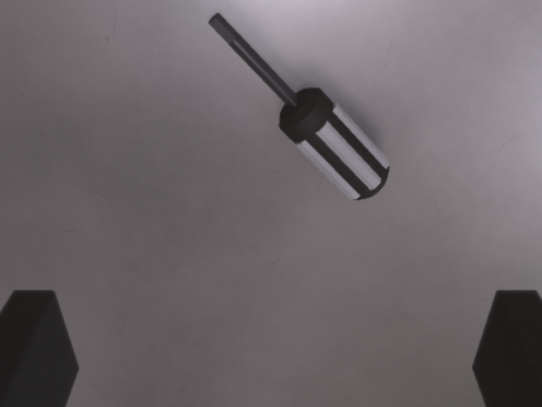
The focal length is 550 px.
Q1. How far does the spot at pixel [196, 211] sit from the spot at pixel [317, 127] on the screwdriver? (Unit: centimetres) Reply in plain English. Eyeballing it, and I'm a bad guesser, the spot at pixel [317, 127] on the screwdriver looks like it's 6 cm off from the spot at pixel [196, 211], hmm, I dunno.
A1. Roughly 7.8cm in a straight line.

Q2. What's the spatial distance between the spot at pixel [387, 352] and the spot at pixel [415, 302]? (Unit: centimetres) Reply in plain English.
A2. roughly 4.1cm

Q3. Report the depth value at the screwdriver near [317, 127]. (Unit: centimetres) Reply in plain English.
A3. That's 20cm.

